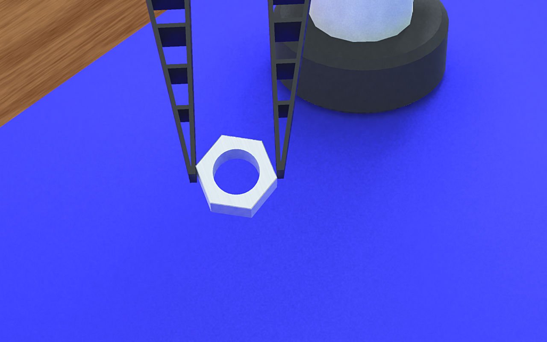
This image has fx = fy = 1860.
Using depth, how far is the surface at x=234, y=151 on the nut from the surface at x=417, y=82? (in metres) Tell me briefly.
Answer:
Close to 0.317 m.
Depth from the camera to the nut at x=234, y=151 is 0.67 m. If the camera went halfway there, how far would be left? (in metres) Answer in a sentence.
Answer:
It works out to 0.335 m.
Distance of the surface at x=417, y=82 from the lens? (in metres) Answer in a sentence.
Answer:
The camera is 0.971 m from the surface at x=417, y=82.
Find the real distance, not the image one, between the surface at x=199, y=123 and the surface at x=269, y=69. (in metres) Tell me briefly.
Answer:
0.06 m
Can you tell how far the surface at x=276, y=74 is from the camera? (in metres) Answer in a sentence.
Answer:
The camera is 0.684 m from the surface at x=276, y=74.
